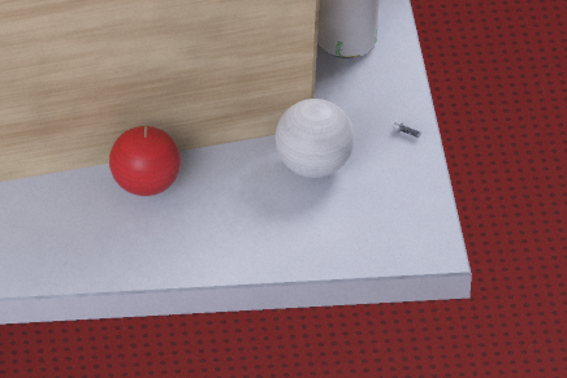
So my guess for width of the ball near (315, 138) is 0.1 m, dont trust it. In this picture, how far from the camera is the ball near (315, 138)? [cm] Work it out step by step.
True size ≈ 6.5 cm
Edge pixels: (276, 138), (354, 138)
Apparent size = 354 - 276 = 78 px
Focal length ≈ 5240 px
Distance = focal length * true size / apparent size = 5240 * 6.5 / 78 = 436.7 cm
